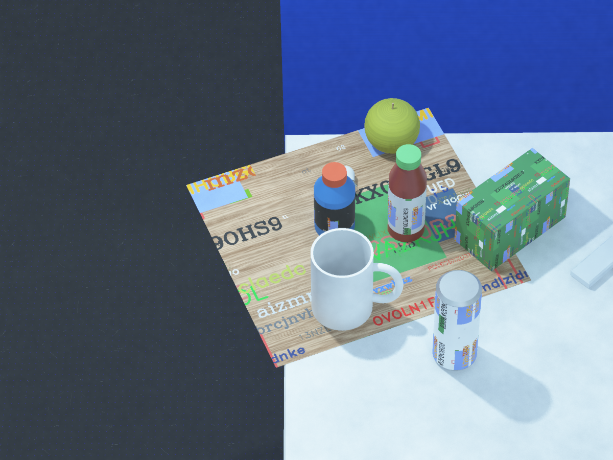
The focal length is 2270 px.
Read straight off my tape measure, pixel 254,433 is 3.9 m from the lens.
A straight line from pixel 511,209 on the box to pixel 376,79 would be 0.7 m long.
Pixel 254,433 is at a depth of 3.9 m.
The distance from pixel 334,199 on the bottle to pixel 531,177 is 0.3 m.
